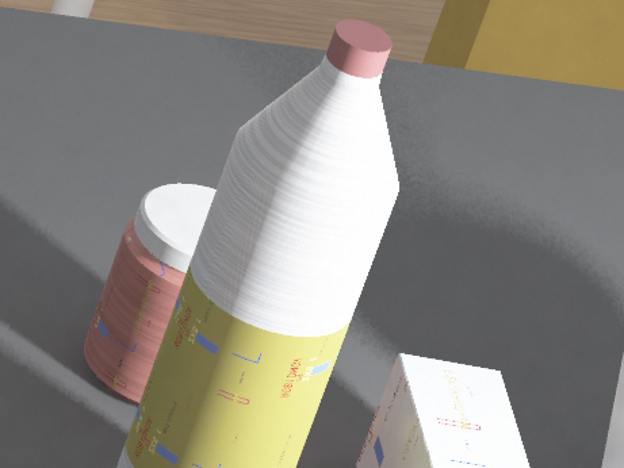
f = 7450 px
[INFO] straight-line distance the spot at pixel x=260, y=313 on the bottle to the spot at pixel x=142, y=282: 0.18 meters
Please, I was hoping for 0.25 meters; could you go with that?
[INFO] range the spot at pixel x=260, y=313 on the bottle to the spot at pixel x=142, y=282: 0.18 meters
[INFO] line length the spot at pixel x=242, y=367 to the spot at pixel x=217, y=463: 0.06 meters
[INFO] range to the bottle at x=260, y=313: 3.8 meters
